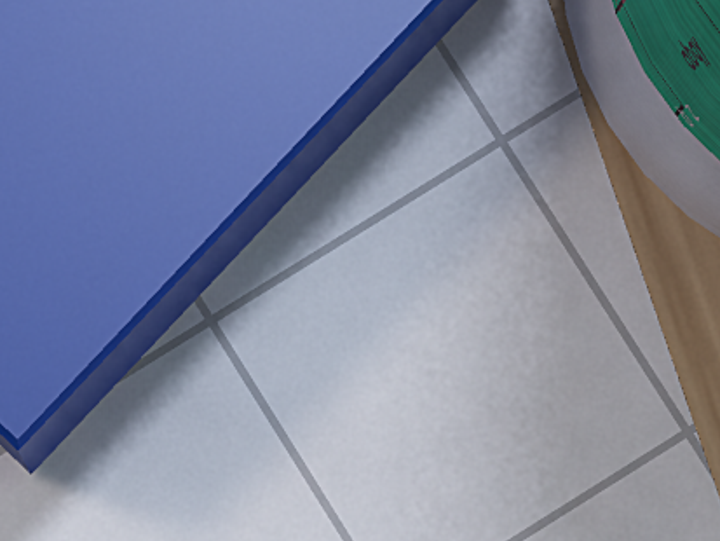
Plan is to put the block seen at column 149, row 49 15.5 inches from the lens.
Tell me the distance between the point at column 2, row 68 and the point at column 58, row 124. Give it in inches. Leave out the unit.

0.4

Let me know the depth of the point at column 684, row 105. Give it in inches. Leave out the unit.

17.9

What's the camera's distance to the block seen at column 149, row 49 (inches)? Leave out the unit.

18

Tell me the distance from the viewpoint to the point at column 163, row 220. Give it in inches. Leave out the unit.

17.9

